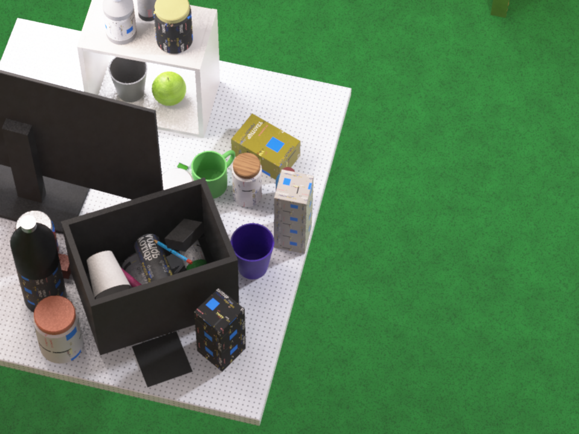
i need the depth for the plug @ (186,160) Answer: Roughly 3.94 meters.
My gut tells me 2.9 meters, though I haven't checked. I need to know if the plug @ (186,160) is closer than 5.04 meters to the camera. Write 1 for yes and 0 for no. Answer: 1
